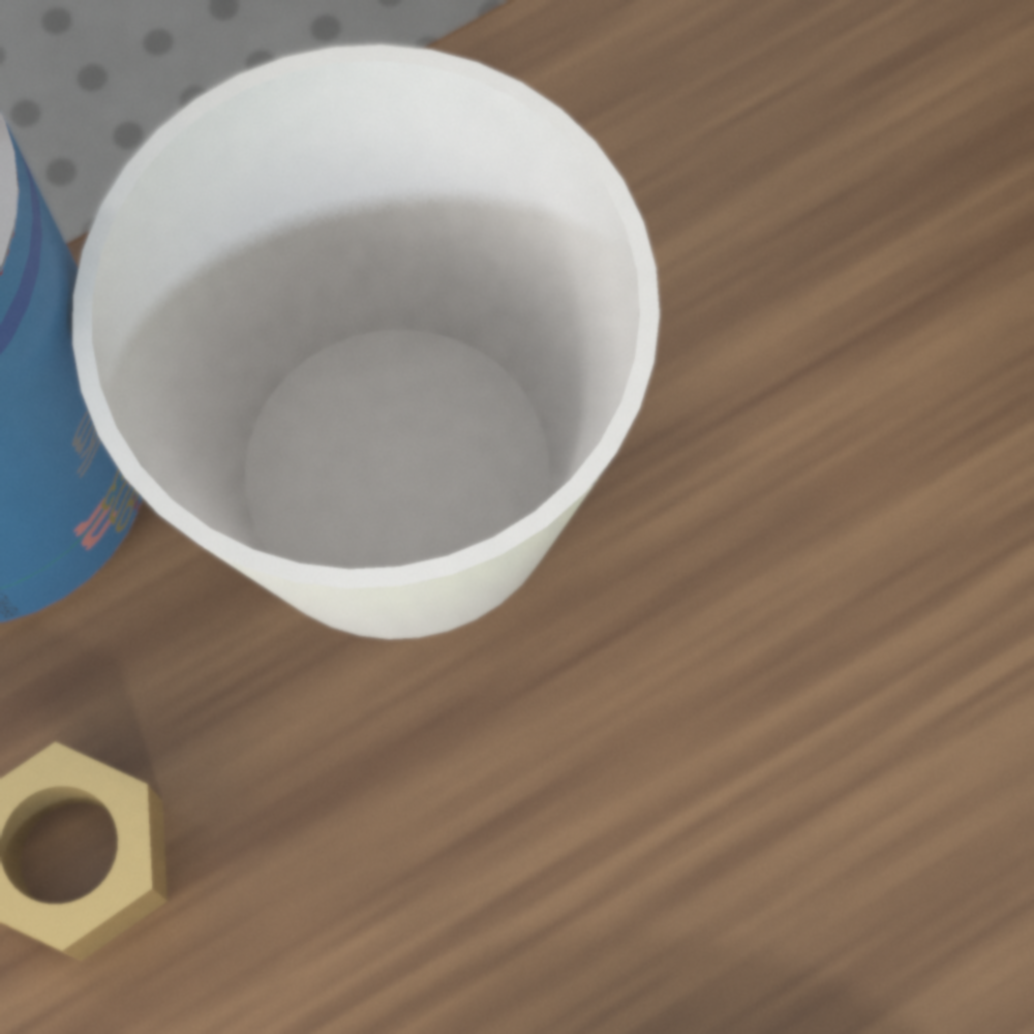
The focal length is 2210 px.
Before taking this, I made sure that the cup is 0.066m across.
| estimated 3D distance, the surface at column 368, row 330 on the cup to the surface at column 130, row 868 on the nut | 0.082m. |
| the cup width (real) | 0.066m. |
